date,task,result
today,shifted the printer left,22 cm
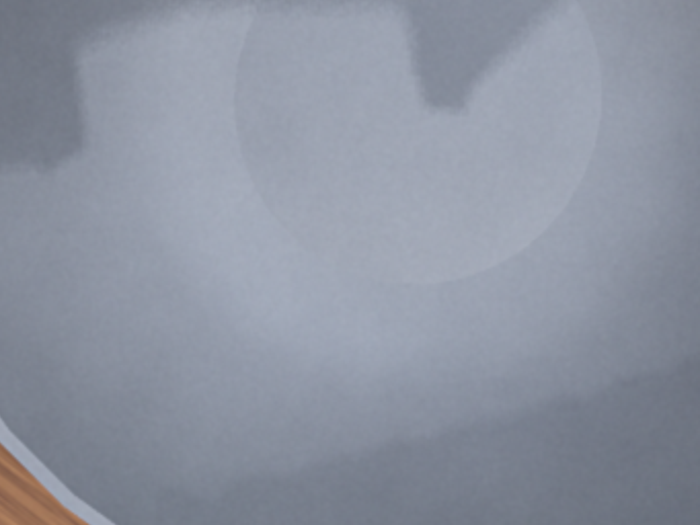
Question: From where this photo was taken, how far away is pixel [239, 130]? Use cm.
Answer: 22.3

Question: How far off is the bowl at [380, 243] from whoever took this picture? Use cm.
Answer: 22.7

